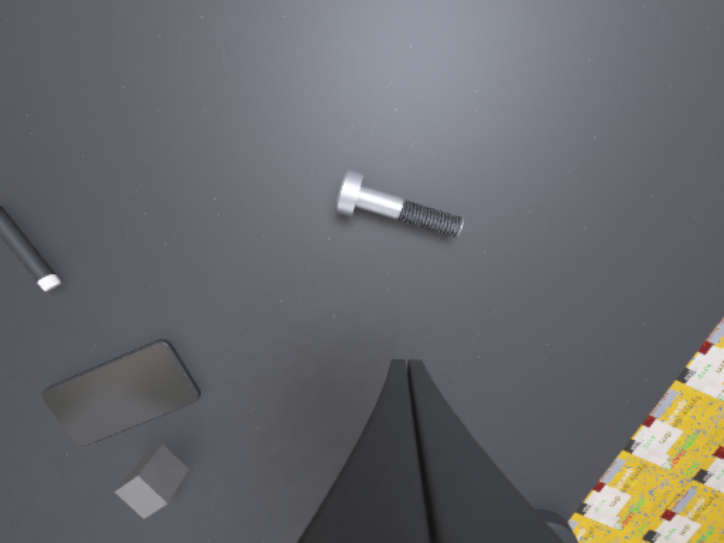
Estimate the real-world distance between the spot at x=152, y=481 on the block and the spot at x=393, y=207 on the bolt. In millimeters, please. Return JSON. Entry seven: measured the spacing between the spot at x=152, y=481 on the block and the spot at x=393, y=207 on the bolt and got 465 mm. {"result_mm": 465}
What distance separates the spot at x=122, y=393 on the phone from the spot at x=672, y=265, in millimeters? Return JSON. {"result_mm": 710}
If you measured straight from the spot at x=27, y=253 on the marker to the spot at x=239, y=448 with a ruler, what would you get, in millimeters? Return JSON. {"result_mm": 362}
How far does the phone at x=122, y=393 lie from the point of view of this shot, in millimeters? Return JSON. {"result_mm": 489}
